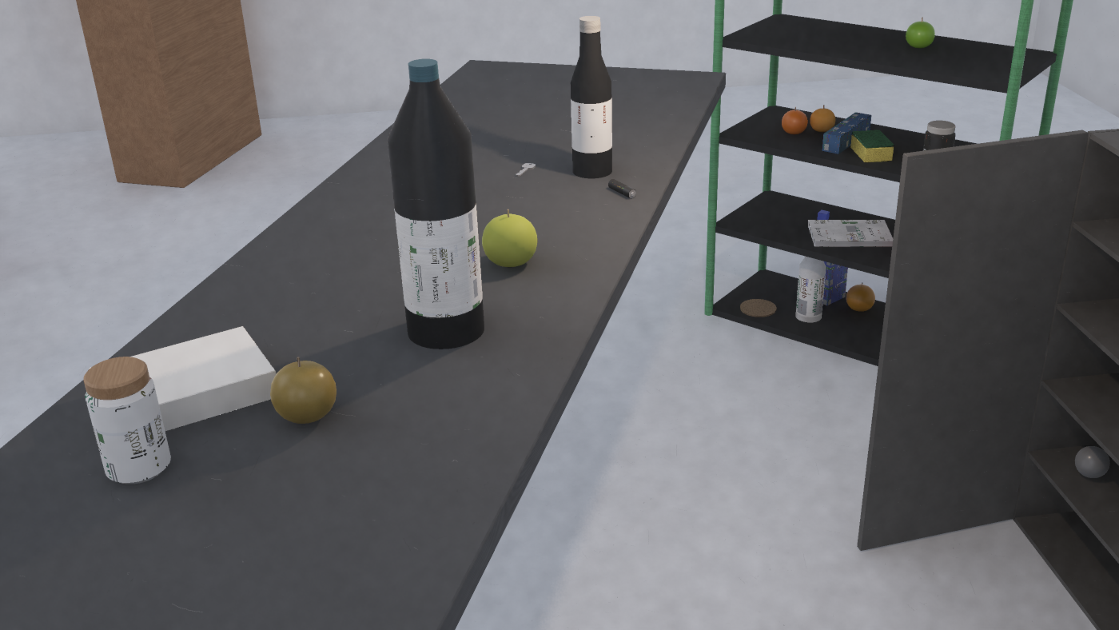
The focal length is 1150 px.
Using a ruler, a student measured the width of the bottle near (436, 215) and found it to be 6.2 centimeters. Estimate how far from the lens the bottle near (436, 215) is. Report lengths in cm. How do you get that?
Physical size = 6.2 cm (given)
Edge pixels: (394, 208), (475, 199)
Size in pixels = sqrt((475 - 394)^2 + (208 - 199)^2) = 81 px
Distance from the camera = focal length * physical size / size in pixels = 1150 * 6.2 / 81 = 88.0 cm
